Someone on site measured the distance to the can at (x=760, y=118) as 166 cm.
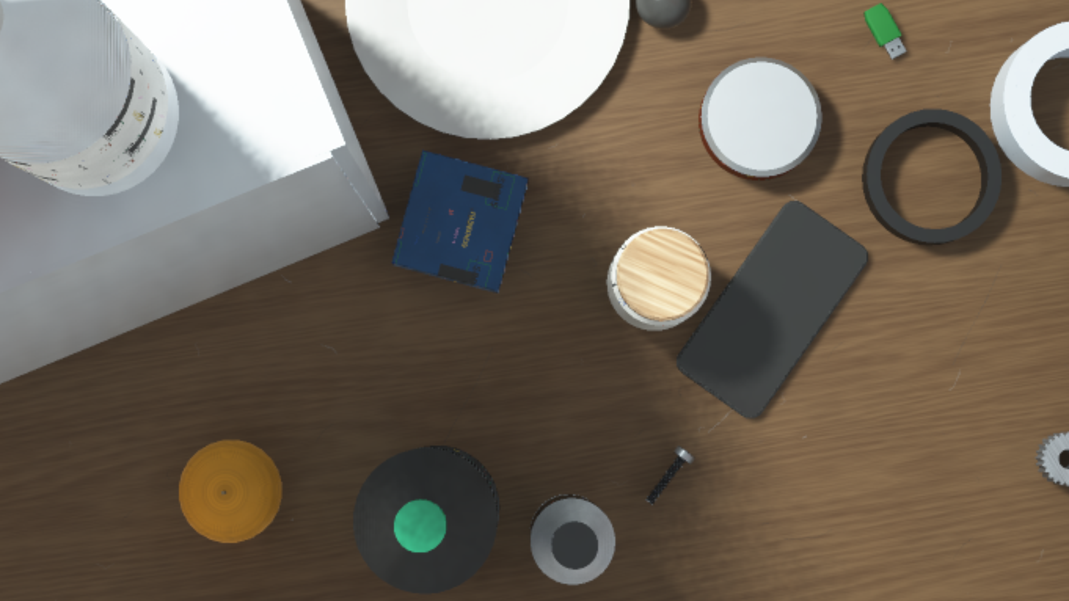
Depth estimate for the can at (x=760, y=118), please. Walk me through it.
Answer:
Depth ≈ 166.0 cm, as given
Answer: 166.0 cm
